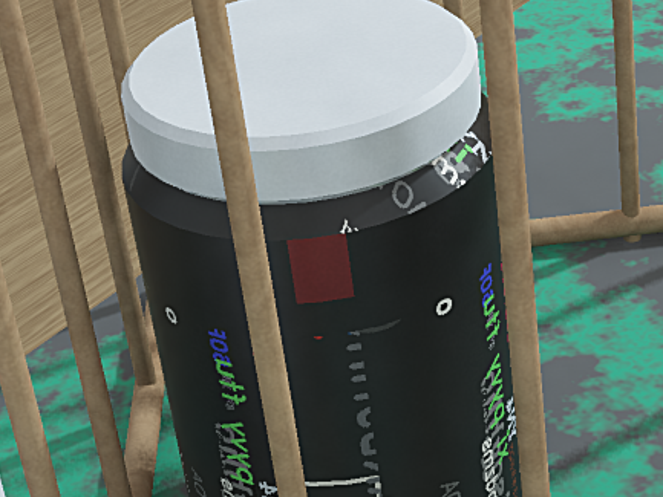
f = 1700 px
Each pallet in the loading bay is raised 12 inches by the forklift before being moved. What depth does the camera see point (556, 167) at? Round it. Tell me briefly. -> Approximately 22 inches.
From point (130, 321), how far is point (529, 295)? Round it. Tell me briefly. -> Around 7 inches.
